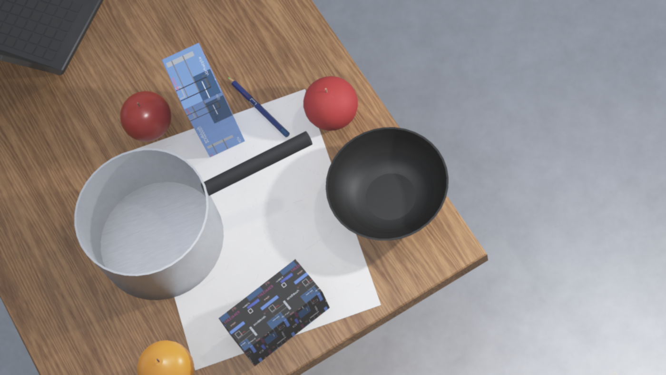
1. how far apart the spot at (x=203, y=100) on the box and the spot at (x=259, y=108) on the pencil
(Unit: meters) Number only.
0.18
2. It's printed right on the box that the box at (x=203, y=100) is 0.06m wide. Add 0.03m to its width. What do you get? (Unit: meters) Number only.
0.09
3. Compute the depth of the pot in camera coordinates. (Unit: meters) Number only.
2.23
